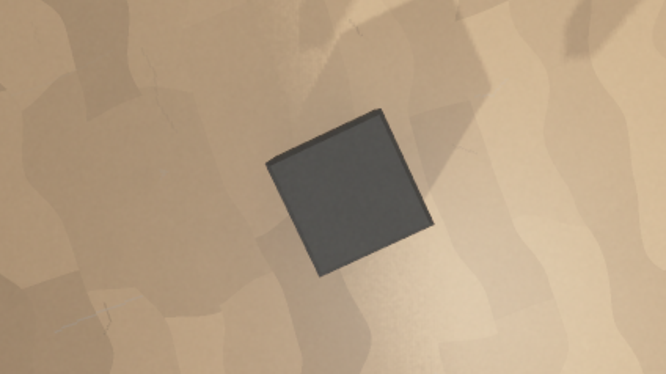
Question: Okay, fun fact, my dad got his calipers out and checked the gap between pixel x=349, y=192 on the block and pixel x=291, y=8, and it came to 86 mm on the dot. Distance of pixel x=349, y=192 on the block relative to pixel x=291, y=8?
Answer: 86 mm

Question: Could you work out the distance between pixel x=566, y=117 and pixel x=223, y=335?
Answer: approx. 170 mm

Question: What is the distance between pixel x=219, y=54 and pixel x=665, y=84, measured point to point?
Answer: approx. 182 mm

